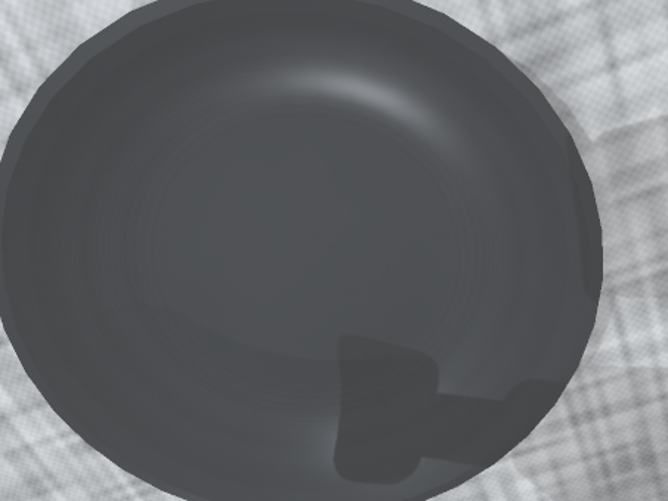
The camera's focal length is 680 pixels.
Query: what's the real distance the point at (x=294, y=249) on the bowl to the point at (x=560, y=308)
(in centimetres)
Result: Roughly 6.9 cm
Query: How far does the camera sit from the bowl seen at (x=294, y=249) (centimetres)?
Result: Roughly 17.9 cm
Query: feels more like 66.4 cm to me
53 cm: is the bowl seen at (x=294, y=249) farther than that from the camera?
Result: No
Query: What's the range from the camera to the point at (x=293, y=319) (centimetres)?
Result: Roughly 18.8 cm
